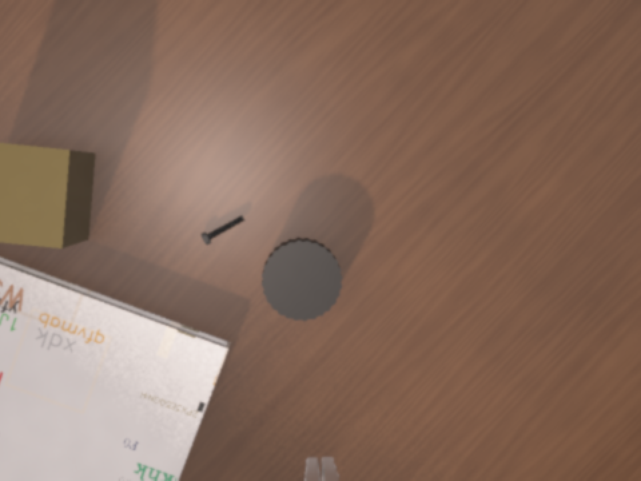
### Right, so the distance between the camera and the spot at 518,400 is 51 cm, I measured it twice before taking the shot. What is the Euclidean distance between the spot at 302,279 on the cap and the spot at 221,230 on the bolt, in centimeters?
~6.4 cm.

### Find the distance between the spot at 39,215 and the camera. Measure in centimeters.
~42.9 cm.

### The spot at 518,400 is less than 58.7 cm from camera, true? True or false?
True.

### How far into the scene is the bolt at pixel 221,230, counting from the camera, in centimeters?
~48.5 cm.

